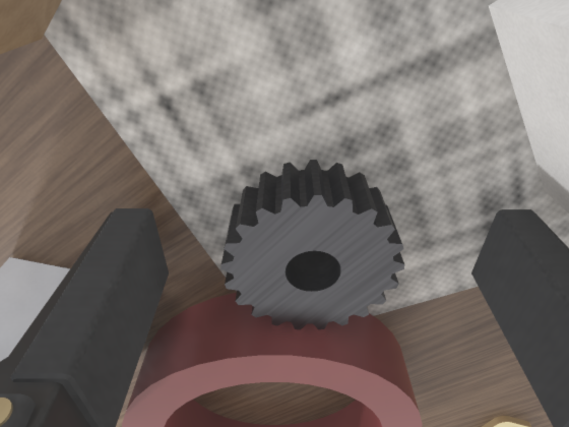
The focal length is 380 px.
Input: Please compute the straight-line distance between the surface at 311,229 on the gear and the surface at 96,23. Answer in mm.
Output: 62 millimetres.
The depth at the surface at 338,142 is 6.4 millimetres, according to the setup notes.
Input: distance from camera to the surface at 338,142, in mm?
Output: It looks closer to 92 millimetres, so I'd double-check that 6.4 millimetres.
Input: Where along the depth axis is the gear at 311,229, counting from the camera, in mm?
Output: 87 millimetres.
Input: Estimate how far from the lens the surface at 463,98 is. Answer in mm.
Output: 85 millimetres.
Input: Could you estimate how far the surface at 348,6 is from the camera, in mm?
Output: 75 millimetres.
